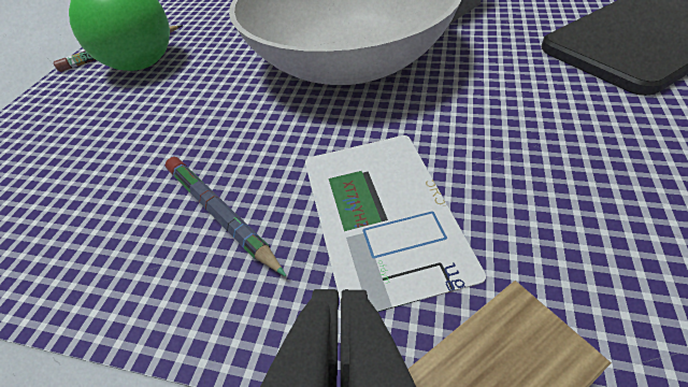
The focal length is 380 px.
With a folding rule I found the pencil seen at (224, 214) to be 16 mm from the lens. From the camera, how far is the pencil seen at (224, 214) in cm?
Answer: That 16 mm doesn't fit this picture. I'd estimate 16.2 centimeters.
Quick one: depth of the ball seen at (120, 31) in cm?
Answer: It's roughly 22.8 centimeters from the lens.
